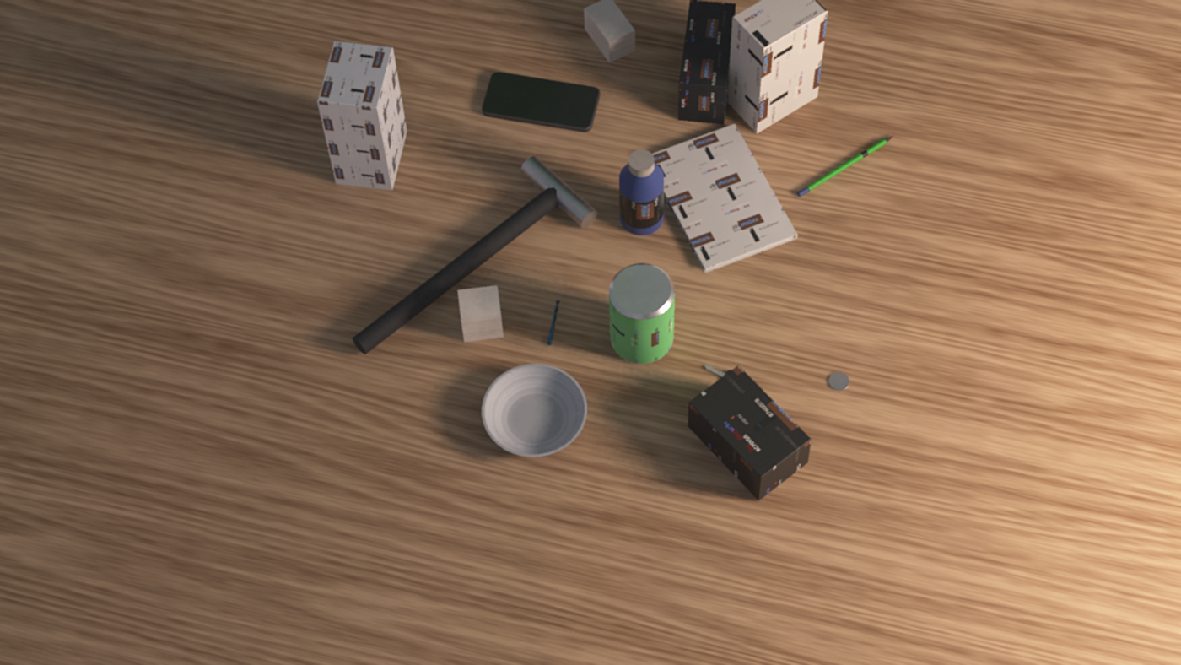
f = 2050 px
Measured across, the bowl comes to 0.12 metres.
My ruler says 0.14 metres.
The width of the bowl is 0.14 metres.
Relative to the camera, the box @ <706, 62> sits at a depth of 2.95 metres.
